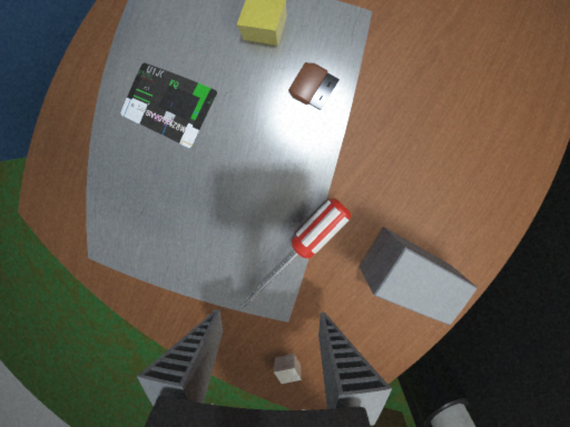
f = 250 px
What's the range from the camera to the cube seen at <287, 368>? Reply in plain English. Estimated at 234 mm.
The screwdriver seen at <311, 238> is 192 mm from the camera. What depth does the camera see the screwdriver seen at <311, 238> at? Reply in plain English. The stated value is 192 mm.
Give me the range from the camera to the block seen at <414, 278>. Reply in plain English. 170 mm from the camera.
